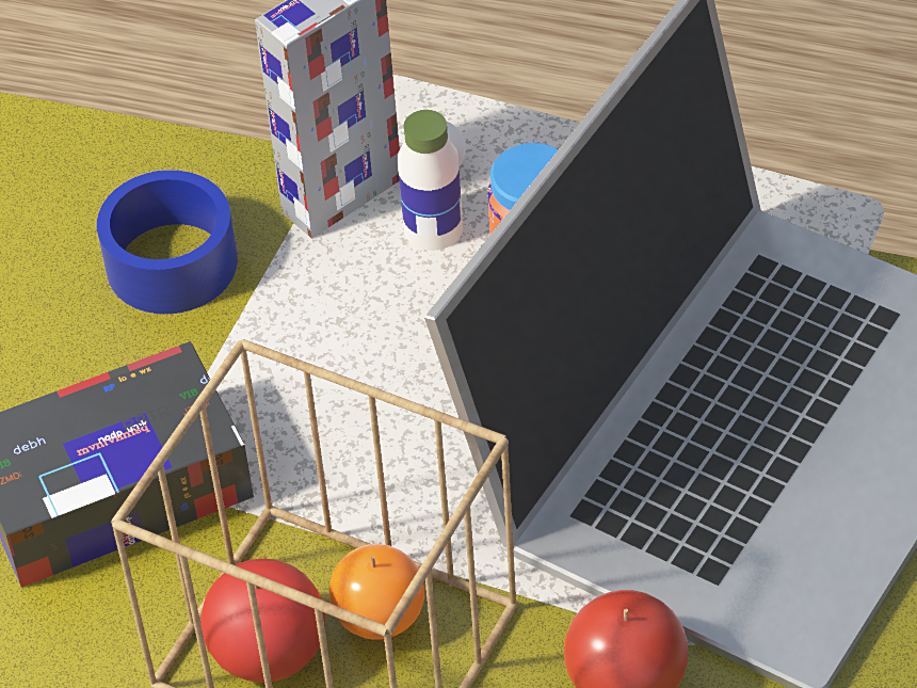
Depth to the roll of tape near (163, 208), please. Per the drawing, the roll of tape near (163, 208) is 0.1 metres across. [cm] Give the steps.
Actual span = 10.0 cm (from the question)
Opposite edges: (102, 256), (232, 228)
Apparent span = √((232 - 102)² + (256 - 228)²) = 133 px
Focal length ≈ 2850 px
Distance = focal length × actual span / apparent span = 2850 × 10.0 / 133 = 214.3 cm
